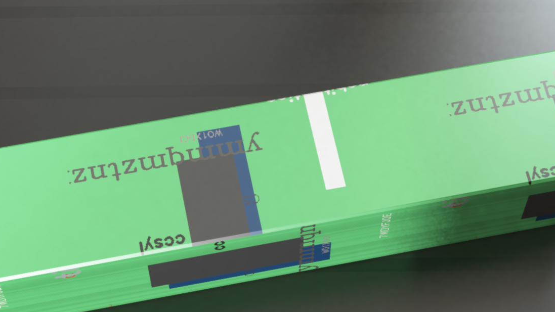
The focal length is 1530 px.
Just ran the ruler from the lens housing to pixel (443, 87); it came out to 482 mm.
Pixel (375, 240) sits 482 mm from the camera.
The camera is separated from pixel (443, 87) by 482 mm.
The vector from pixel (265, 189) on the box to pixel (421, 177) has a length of 48 mm.
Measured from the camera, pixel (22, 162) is 470 mm away.
